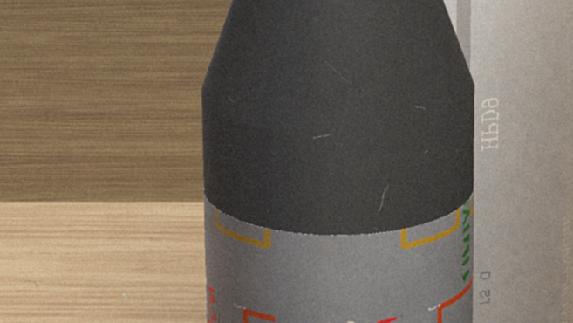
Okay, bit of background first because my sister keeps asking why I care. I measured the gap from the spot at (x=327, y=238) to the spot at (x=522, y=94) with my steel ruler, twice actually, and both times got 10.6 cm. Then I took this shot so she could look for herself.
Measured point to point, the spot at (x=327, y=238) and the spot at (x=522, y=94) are 10.6 cm apart.
